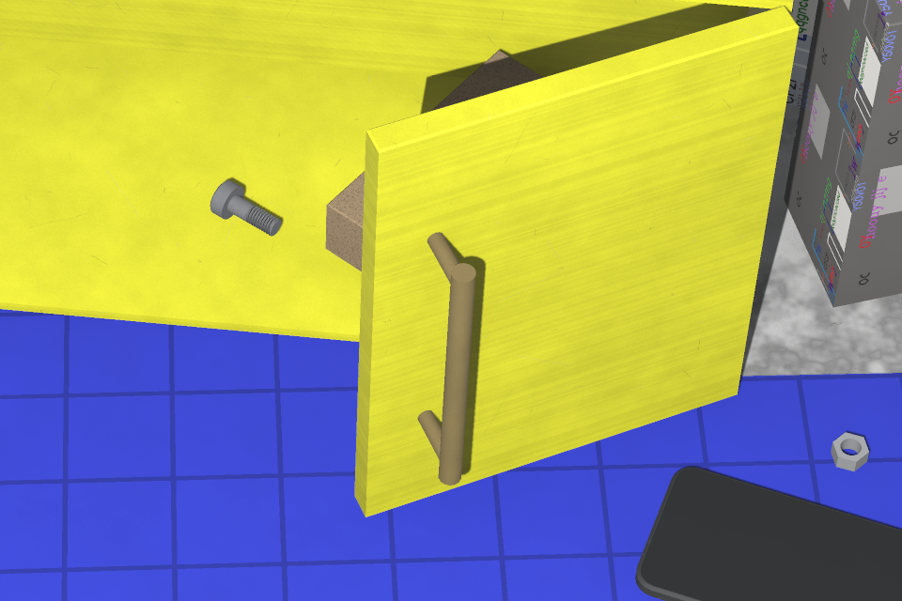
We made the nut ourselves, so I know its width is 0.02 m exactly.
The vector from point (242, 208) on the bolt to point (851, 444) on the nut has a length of 0.36 m.
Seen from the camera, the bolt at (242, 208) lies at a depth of 1.98 m.
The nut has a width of 0.02 m.
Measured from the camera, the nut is 1.91 m away.
